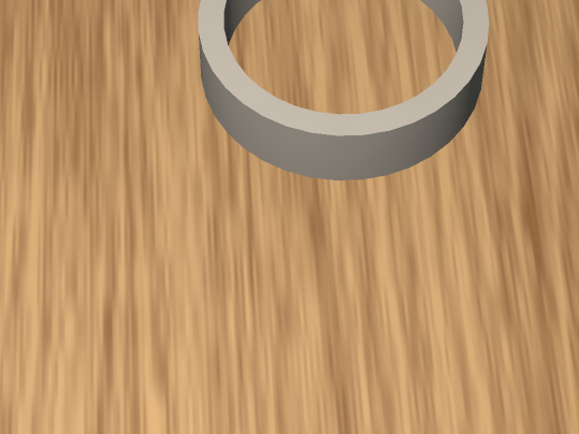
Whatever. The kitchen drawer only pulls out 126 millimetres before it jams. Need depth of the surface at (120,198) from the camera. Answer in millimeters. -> 626
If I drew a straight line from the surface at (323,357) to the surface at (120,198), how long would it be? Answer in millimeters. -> 85
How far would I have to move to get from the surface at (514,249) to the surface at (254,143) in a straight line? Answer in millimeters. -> 88
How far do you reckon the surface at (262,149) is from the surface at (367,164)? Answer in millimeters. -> 34
